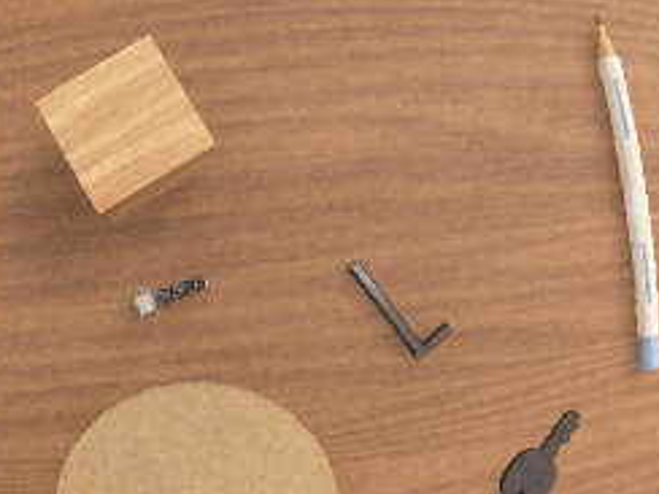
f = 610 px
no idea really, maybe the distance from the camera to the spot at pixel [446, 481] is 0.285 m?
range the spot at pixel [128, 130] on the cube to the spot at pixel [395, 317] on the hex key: 0.103 m
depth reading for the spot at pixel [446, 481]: 0.208 m
